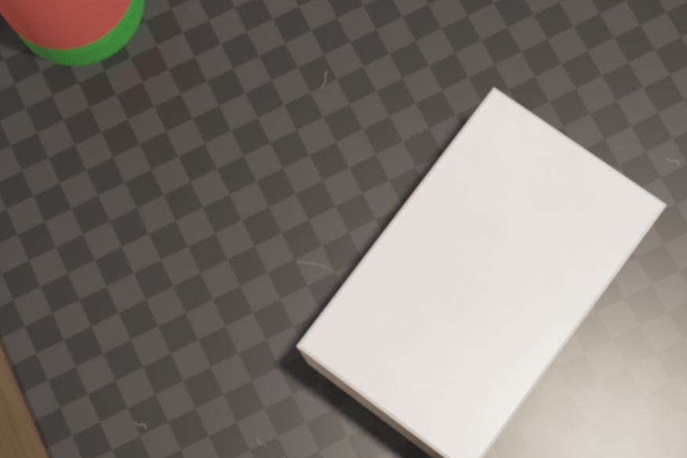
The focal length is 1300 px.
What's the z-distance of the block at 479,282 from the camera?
It's 36.2 centimeters away.
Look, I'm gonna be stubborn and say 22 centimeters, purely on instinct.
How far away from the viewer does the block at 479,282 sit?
Its depth is about 36.2 centimeters.
